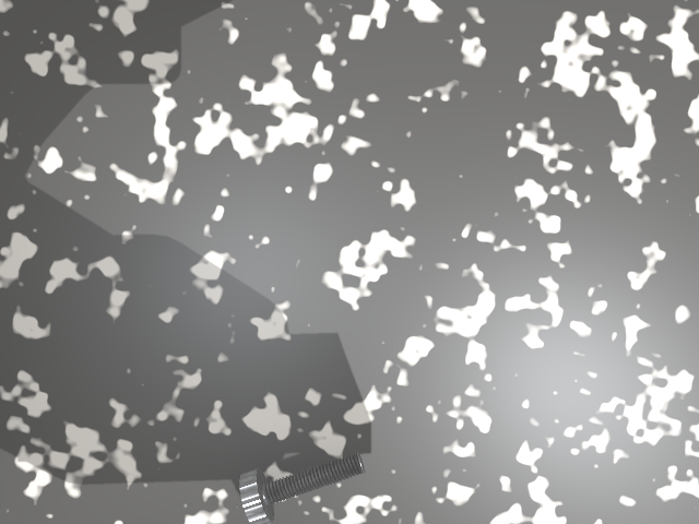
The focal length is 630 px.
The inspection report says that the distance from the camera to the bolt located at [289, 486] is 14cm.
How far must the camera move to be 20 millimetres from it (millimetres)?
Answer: It works out to 120 millimetres.
